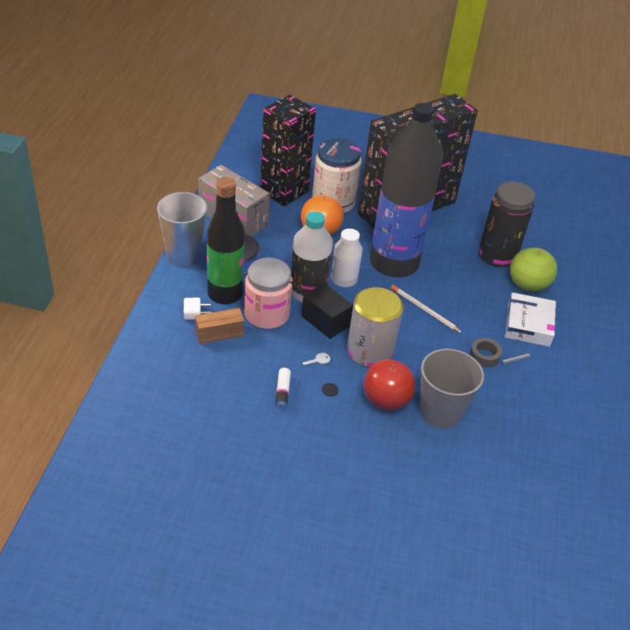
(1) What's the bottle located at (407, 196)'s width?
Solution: The true width of the bottle located at (407, 196) is 0.09 metres.
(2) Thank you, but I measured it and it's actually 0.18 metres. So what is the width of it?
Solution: The physical width of the bottle located at (407, 196) comes out to 0.18 metres.
